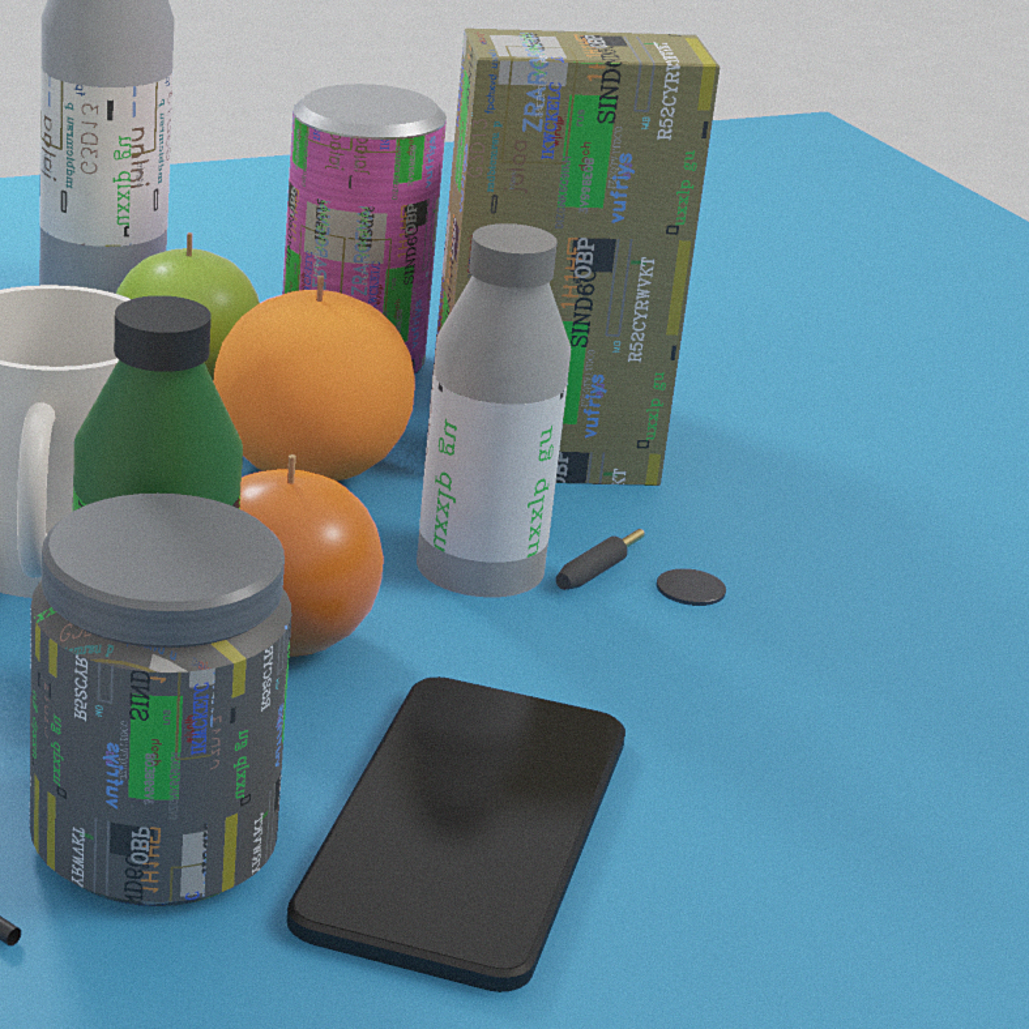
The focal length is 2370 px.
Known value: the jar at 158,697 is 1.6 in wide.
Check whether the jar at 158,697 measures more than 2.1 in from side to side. no
